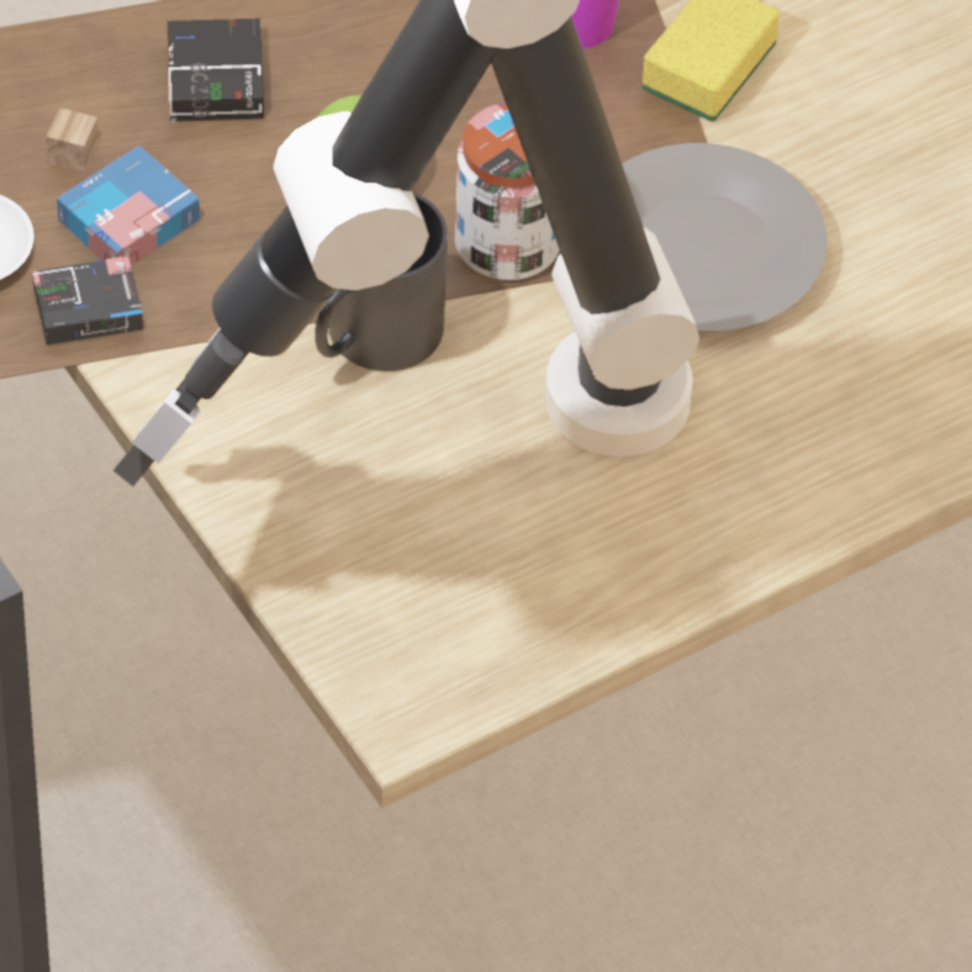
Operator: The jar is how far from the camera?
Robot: 3.82 m.
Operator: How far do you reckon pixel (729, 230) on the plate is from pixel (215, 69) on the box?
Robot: 0.42 m.
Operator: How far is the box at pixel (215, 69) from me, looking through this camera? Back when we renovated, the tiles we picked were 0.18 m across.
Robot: 3.99 m.
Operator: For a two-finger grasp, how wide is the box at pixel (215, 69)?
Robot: 0.07 m.
